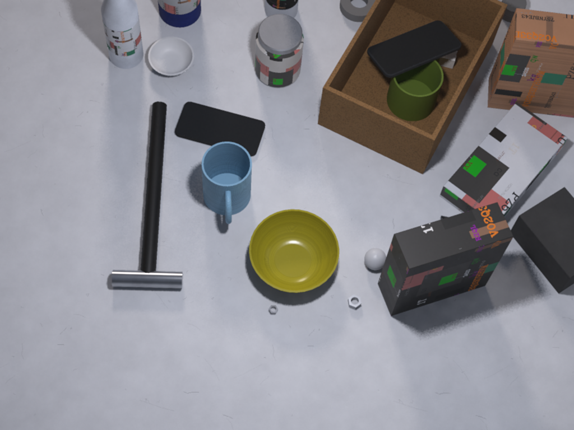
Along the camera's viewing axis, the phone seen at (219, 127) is 190 centimetres out.
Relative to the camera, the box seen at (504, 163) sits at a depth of 186 centimetres.
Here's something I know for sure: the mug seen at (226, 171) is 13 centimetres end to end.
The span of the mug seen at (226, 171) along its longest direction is 13 centimetres.
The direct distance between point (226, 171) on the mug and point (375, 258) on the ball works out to 29 centimetres.
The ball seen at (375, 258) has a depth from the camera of 179 centimetres.
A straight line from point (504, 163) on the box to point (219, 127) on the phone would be 48 centimetres long.
